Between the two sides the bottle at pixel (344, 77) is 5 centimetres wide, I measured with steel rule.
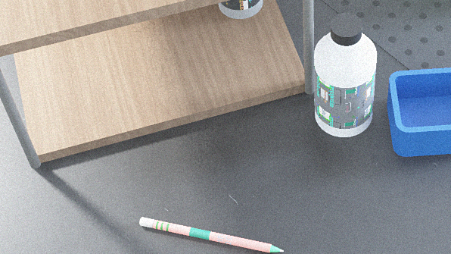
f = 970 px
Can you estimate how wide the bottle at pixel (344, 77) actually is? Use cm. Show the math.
True size ~ 5.0 cm, as given
No estimate is needed, so the answer is 5.0 cm.
